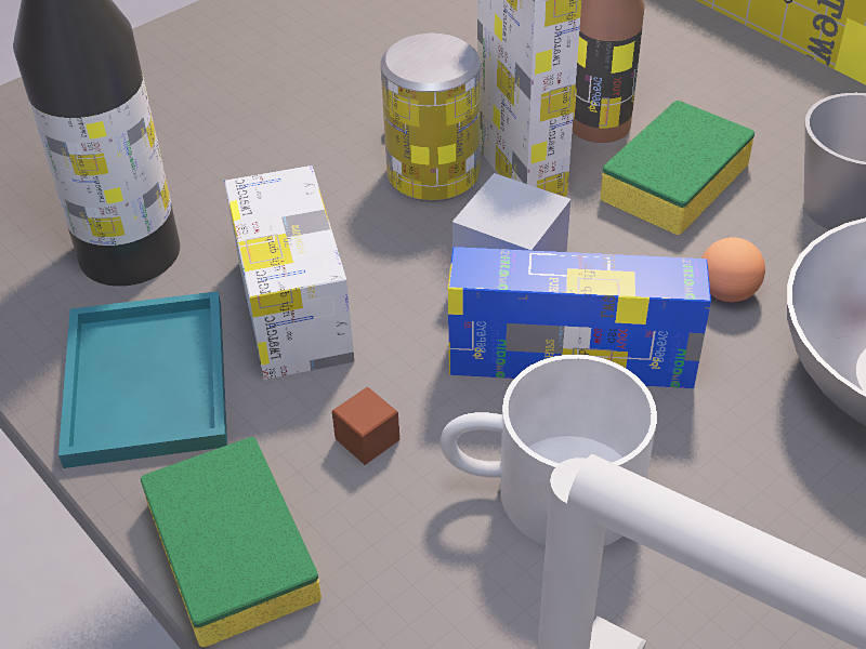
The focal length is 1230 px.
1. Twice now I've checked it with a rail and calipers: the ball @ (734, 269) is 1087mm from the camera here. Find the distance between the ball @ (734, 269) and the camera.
1087mm.
